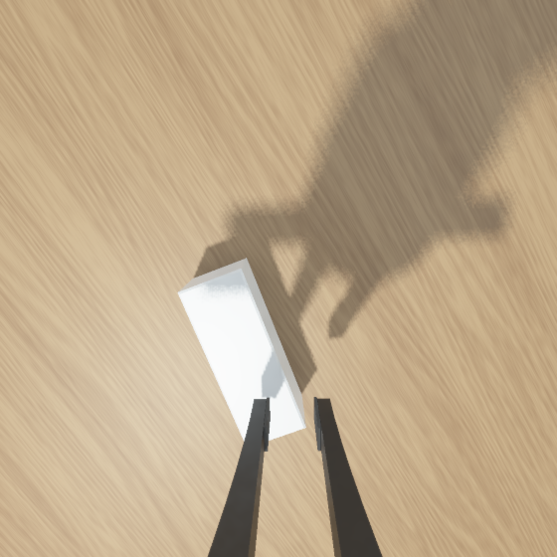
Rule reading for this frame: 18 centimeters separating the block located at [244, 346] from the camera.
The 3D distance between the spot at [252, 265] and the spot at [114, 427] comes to 13 centimeters.
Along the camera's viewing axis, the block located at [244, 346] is 18 centimeters out.
